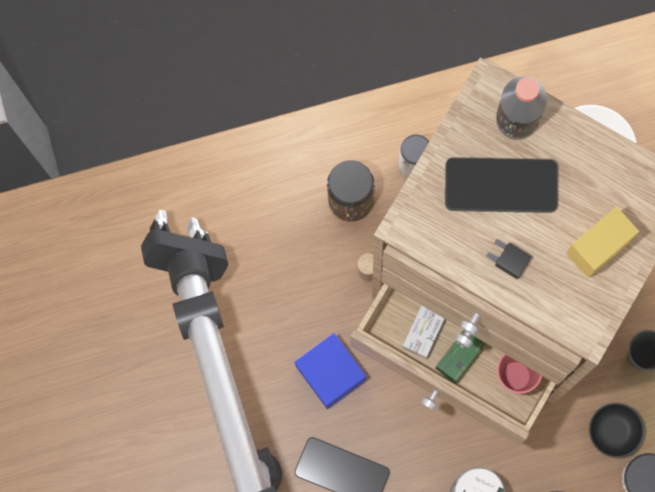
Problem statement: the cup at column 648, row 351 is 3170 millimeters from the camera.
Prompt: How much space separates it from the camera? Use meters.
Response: The stated value is 3.17 meters.

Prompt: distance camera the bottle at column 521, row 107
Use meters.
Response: The depth is 2.49 meters.

